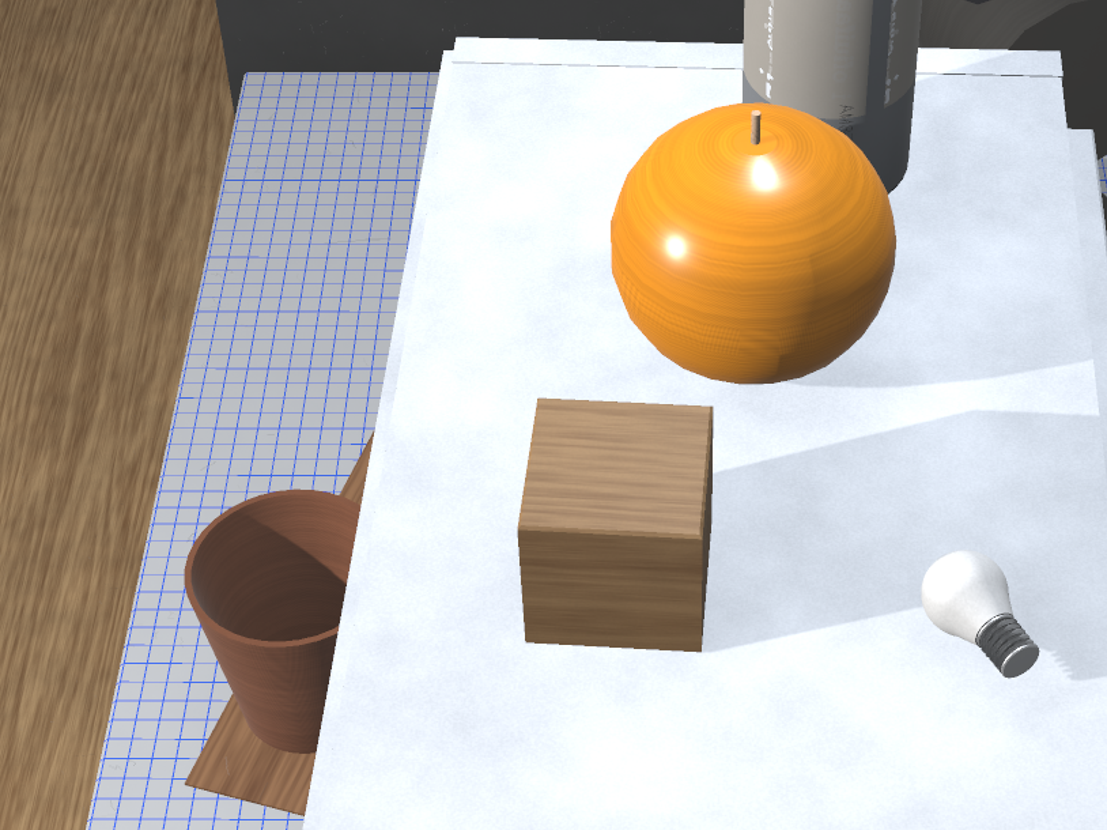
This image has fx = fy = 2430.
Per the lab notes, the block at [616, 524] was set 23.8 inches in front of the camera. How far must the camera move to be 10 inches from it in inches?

13.8 inches

